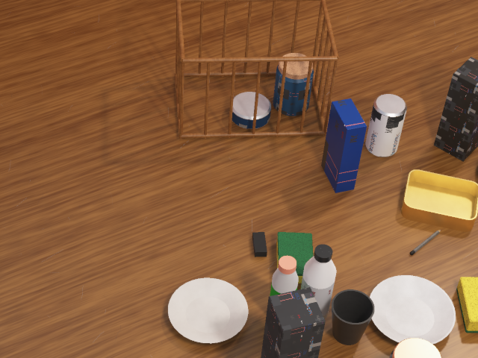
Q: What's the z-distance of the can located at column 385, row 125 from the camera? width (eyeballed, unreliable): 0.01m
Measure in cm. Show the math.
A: Actual size: about 6.3 cm
Edge pixels: (370, 122), (401, 129)
Apparent size = sqrt((401 - 370)^2 + (129 - 122)^2) = 32 px
Focal length: about 1040 px
Distance from the camera = focal length * actual size / apparent size = 1040 * 6.3 / 32 = 204.8 cm
